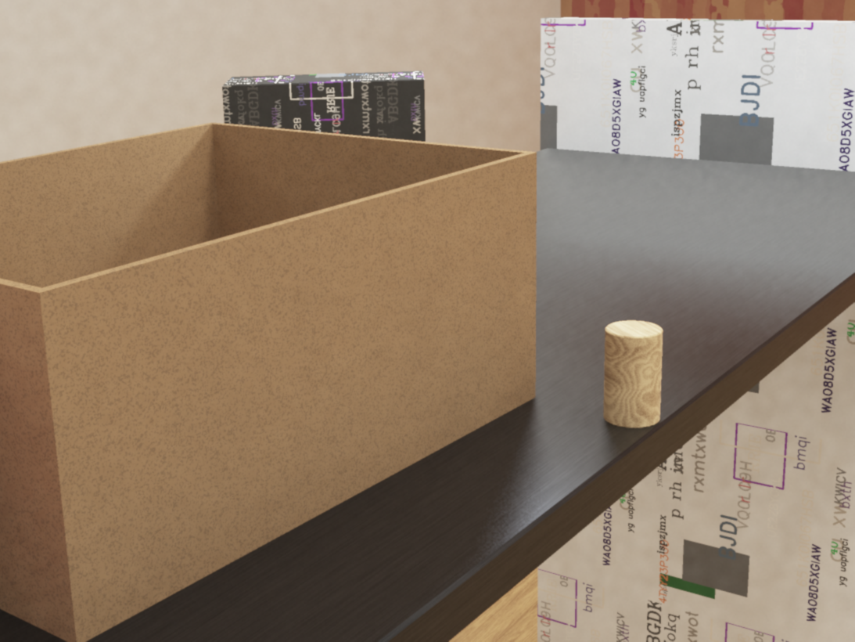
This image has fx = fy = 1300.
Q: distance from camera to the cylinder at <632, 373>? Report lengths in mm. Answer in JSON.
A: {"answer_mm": 827}
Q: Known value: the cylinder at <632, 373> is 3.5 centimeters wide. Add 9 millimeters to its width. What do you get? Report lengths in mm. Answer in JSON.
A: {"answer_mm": 44}
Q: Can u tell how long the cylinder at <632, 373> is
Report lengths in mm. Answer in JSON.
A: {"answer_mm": 68}
